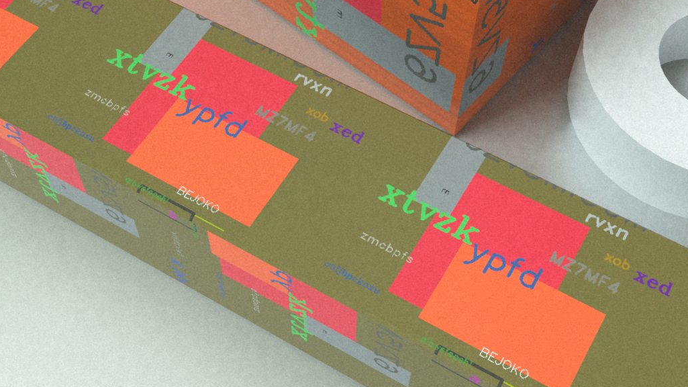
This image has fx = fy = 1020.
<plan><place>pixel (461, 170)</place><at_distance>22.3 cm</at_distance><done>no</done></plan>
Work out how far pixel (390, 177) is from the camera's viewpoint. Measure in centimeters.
21 centimeters
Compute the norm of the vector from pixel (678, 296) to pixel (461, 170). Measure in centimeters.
4.9 centimeters
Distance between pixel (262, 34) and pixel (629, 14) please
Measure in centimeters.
9.6 centimeters
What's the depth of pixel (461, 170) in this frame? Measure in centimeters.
21.1 centimeters
